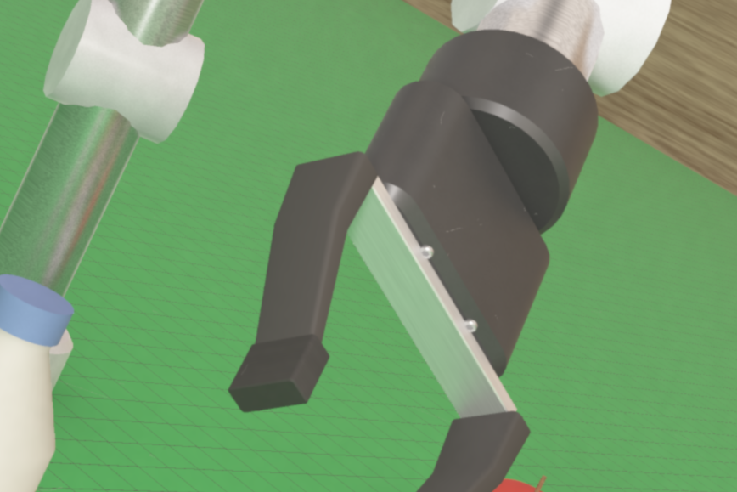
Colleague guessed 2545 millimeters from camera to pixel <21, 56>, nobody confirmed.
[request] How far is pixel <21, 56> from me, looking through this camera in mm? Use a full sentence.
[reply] The distance between the lens and pixel <21, 56> is 2099 millimeters.
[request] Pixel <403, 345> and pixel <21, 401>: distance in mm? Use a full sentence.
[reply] The Euclidean distance from pixel <403, 345> to pixel <21, 401> measures 953 millimeters.
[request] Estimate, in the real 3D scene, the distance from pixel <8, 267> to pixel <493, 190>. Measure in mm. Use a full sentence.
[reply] The straight-line distance between pixel <8, 267> and pixel <493, 190> is 478 millimeters.
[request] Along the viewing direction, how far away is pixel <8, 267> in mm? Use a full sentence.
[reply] Seen from the camera, pixel <8, 267> lies at a depth of 1220 millimeters.
